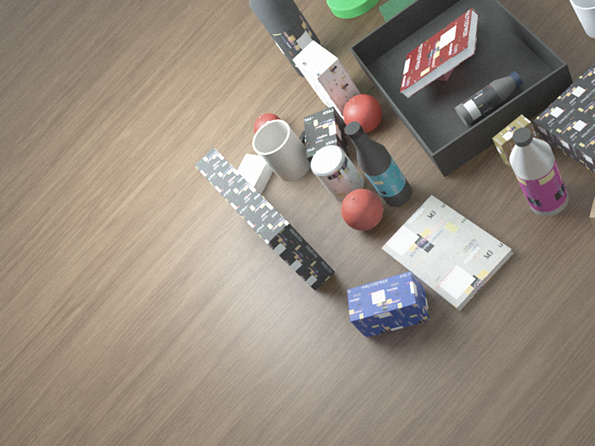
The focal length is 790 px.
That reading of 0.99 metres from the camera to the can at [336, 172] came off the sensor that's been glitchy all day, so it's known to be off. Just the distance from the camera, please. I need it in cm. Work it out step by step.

Physical size ≈ 10.7 cm
Opposite edges: (319, 149), (350, 192)
Apparent size = √((350 − 319)² + (192 − 149)²) = 53 px
Distance = focal length × physical size ÷ apparent size = 790 × 10.7 ÷ 53 = 159.5 cm
